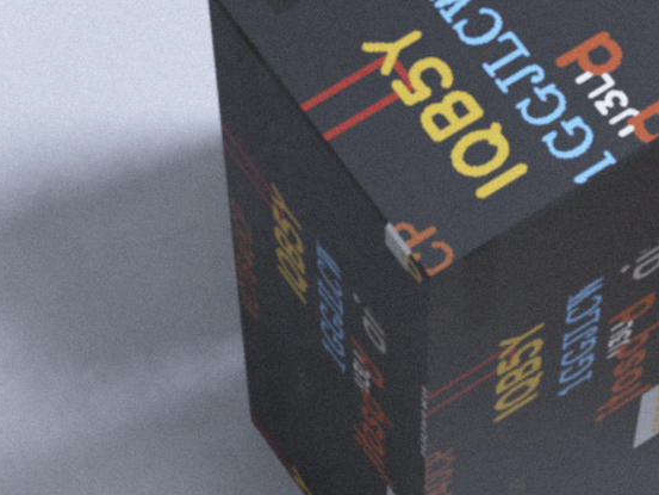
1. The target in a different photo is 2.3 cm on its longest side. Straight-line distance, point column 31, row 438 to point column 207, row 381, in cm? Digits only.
4.4
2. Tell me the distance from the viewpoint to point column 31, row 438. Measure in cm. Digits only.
76.3
